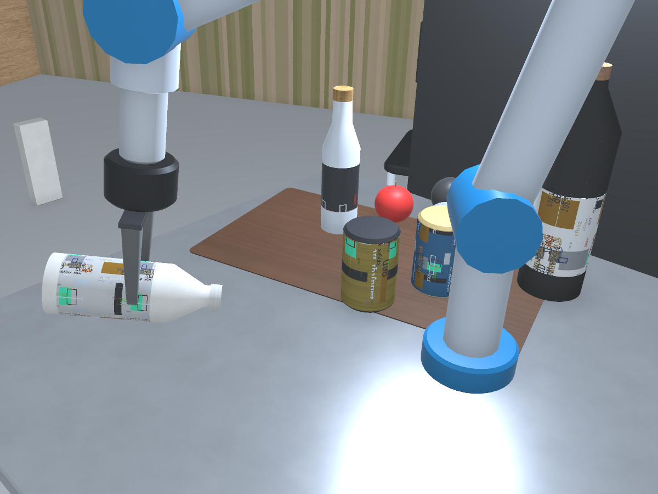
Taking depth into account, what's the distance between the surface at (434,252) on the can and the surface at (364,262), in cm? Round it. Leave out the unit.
10

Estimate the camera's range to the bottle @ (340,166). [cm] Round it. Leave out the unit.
95

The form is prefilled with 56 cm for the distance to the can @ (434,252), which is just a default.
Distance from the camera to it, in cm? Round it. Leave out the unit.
82

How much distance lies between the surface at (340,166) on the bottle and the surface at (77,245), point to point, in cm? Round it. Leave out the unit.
180

